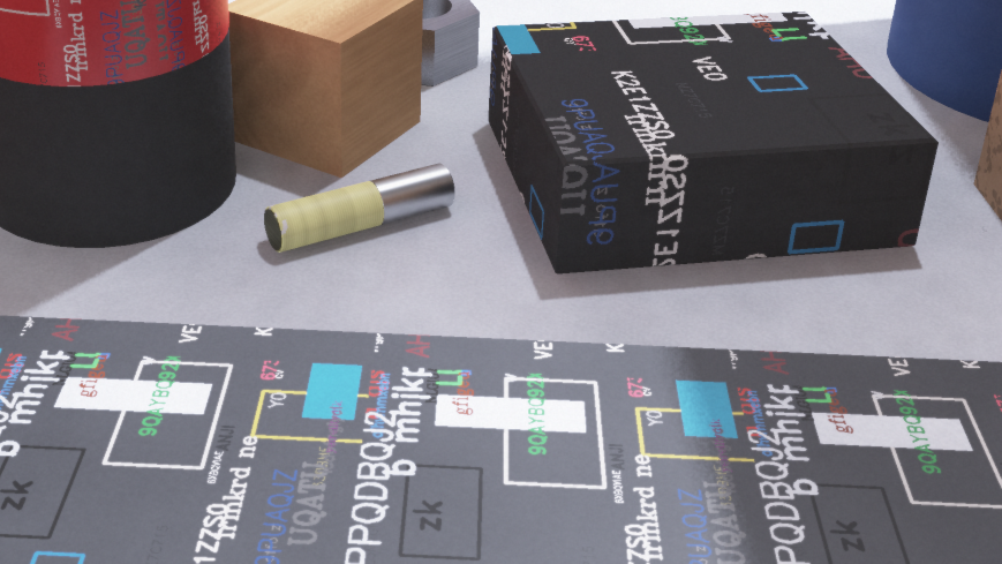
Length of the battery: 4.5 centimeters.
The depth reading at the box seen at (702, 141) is 29.9 centimeters.
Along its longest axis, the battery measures 4.5 centimeters.
